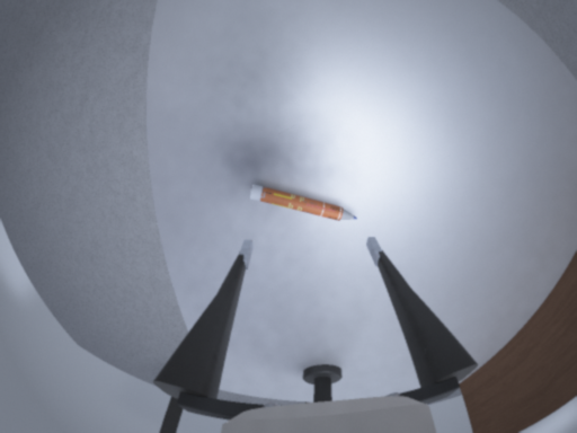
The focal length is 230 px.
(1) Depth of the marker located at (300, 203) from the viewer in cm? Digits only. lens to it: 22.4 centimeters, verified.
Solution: 22.4
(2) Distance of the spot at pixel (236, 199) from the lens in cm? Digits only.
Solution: 24.2
